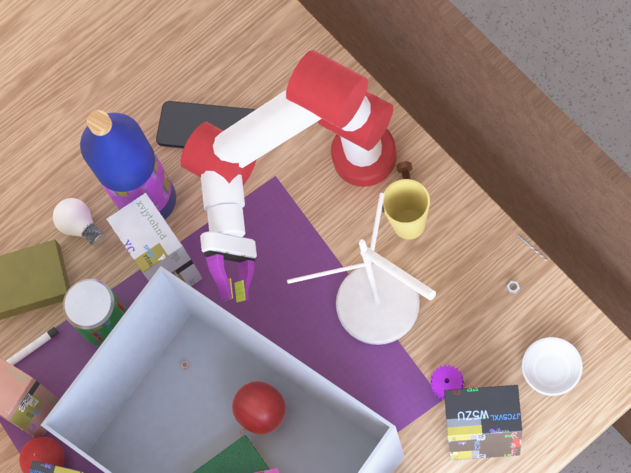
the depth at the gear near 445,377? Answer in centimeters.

218 cm

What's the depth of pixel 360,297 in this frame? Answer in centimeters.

224 cm

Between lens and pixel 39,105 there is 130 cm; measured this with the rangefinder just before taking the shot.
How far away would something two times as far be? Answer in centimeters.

260 cm

